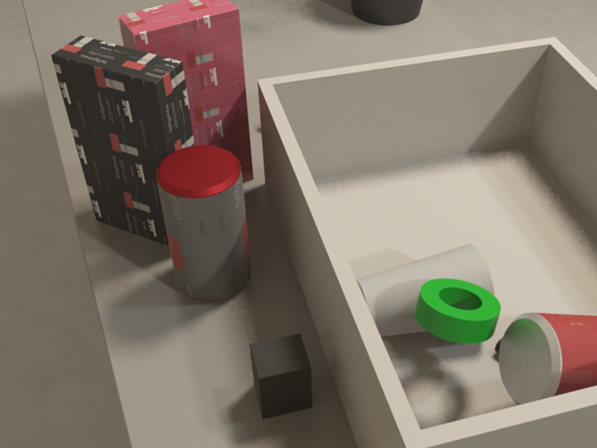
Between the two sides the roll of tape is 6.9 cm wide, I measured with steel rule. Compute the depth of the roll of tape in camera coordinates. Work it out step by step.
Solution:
Real size = 6.9 cm (given)
Edges: (418, 301), (497, 320)
Size in pixels = √((497 - 418)² + (320 - 301)²) = 81 px
Focal length ≈ 770 px
Distance = focal length × real size / size in pixels = 770 × 6.9 / 81 = 65.6 cm
